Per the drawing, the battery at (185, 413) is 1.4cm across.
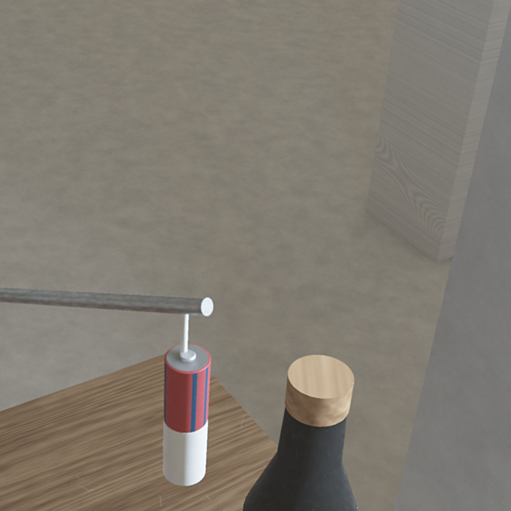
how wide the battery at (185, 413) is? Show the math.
Real size: about 1.4 cm (as stated)
There's nothing to calculate: the width is 1.4 cm.
